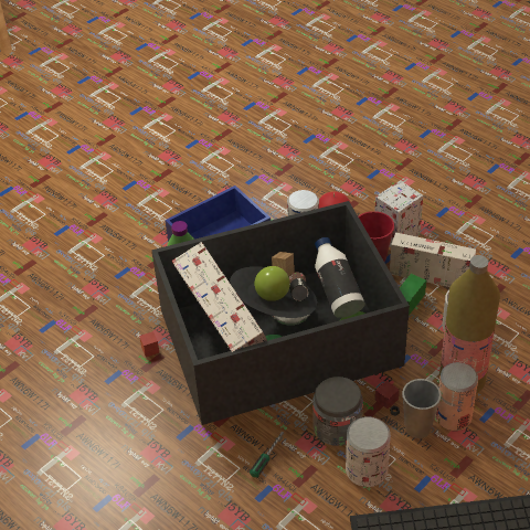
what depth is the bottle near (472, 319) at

roughly 1.84 m

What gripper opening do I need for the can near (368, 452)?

roughly 0.07 m

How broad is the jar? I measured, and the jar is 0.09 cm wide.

0.09 cm can't be right. It looks like about 0.09 m.

